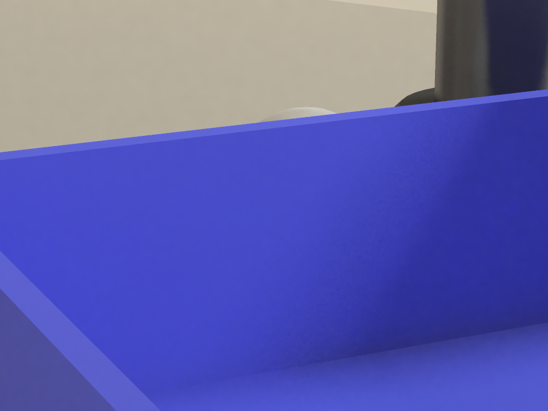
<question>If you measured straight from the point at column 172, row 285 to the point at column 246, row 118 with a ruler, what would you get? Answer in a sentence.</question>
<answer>From the point at column 172, row 285 to the point at column 246, row 118 it is 3.845 meters.</answer>
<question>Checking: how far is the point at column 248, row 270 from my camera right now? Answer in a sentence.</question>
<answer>The distance from the camera to the point at column 248, row 270 is 0.519 meters.</answer>
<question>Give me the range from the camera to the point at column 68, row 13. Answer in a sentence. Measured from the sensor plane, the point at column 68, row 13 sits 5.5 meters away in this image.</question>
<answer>The point at column 68, row 13 is at a depth of 5.5 meters.</answer>
